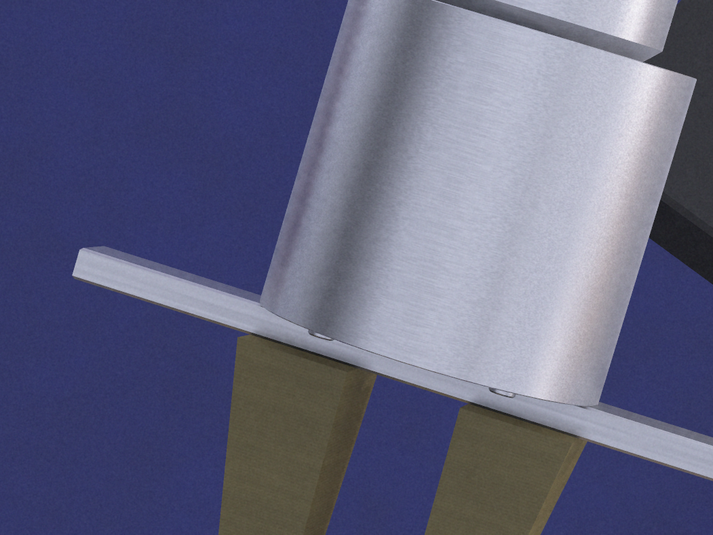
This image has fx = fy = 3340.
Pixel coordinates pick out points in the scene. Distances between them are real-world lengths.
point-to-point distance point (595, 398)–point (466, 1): 7.6cm
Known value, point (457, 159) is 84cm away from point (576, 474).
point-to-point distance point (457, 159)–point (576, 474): 84cm
